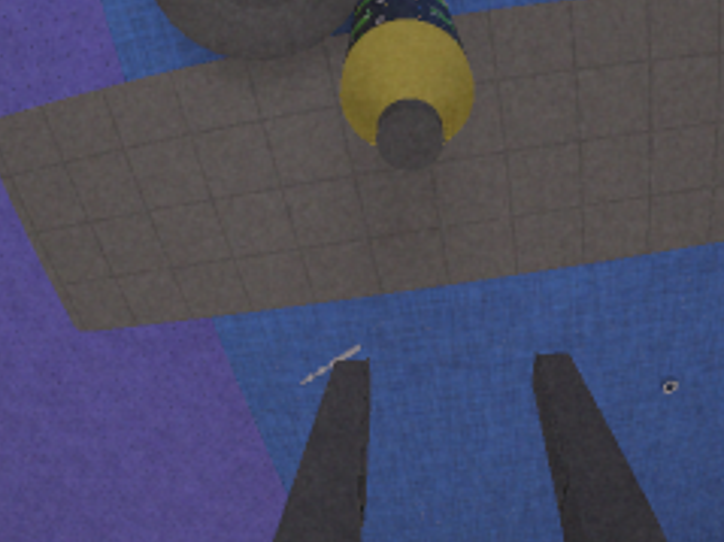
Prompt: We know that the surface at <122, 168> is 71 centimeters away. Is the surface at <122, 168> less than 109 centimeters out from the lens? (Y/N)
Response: Y

